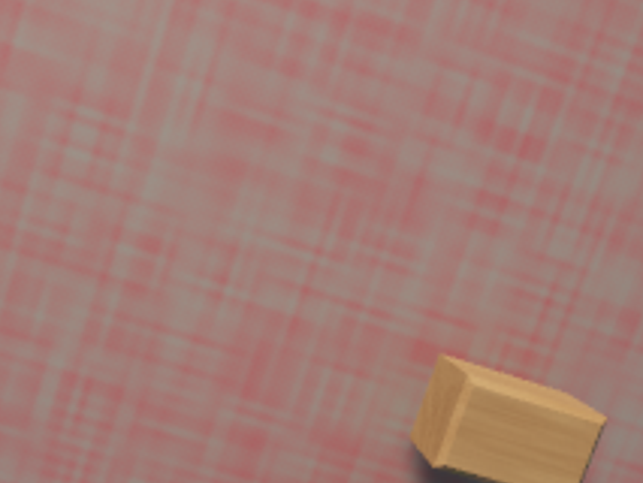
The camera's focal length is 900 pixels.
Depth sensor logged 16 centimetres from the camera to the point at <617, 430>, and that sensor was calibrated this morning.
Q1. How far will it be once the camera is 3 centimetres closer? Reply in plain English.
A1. It works out to 13 centimetres.

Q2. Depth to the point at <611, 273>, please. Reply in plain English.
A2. The depth is 15.7 centimetres.

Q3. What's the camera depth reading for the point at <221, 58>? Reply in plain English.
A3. It's 14.5 centimetres away.

